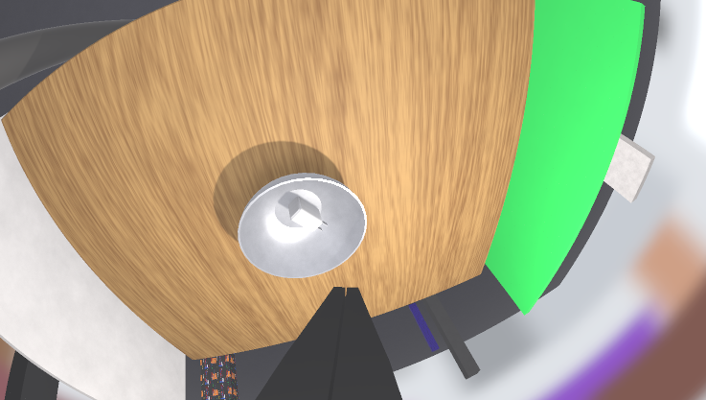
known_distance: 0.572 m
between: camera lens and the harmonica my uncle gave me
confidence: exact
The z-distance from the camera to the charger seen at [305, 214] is 0.401 m.
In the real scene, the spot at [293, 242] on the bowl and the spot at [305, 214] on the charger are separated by 0.088 m, point to point.
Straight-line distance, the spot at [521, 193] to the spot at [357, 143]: 0.451 m.
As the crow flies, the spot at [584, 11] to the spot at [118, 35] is 0.689 m.
